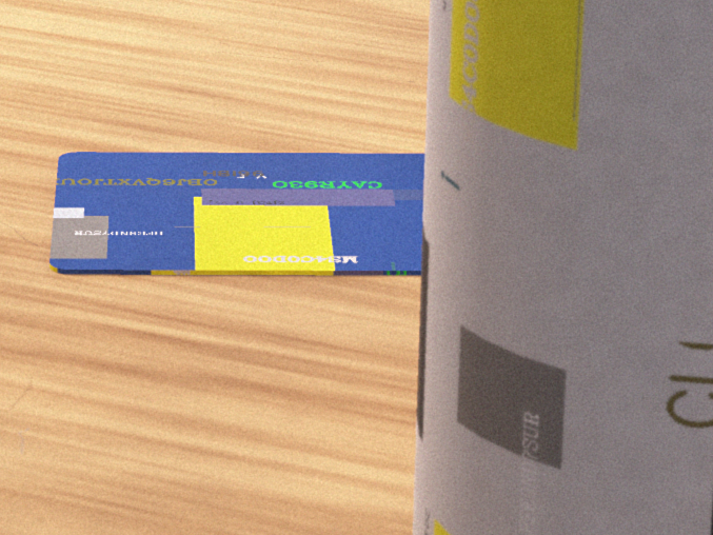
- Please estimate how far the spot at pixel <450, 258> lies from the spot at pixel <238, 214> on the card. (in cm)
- 25.9 centimetres.
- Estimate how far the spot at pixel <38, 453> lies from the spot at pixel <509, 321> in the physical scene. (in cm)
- 18.8 centimetres.
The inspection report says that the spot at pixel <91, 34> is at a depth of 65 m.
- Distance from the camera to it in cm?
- It looks closer to 65.2 centimetres, so I'd double-check that 65 m.
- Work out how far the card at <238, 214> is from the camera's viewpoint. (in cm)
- 56.3 centimetres.
